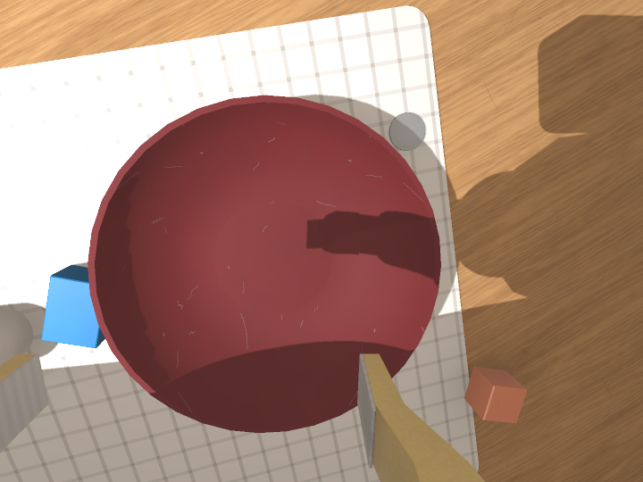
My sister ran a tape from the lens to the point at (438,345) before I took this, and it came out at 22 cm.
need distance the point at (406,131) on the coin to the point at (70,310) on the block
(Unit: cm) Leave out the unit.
17.8
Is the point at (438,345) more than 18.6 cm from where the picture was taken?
Yes.
